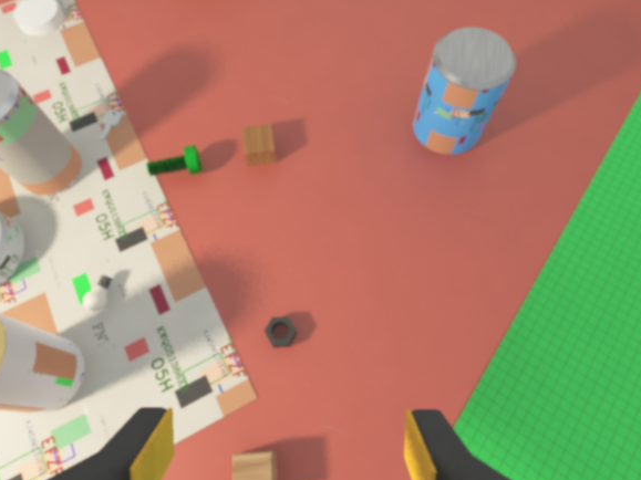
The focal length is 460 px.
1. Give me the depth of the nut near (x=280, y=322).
~421 mm
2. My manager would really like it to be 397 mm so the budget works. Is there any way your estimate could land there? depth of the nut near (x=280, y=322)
~421 mm
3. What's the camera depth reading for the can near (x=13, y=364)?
~314 mm
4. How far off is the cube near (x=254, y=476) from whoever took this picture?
~352 mm
